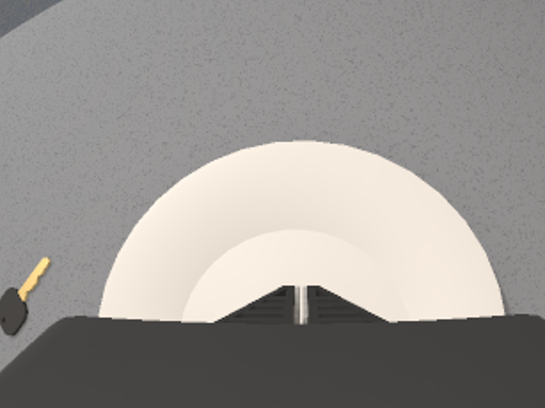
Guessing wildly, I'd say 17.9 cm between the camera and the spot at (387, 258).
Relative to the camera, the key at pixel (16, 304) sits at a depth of 21 cm.
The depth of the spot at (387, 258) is 17.4 cm.
